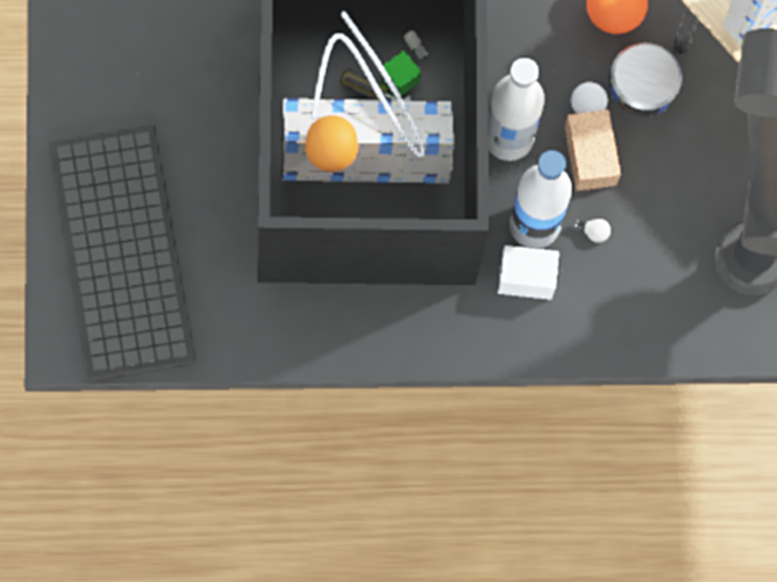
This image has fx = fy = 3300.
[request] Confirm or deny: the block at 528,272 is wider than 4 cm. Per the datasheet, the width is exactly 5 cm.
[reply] yes
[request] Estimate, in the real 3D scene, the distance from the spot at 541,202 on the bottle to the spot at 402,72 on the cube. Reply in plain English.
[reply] As the crow flies, the spot at 541,202 on the bottle to the spot at 402,72 on the cube is 23 cm.
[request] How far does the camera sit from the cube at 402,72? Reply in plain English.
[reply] The cube at 402,72 sits 322 cm from the camera.
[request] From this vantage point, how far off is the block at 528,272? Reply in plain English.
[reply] The camera is separated from the block at 528,272 by 315 cm.
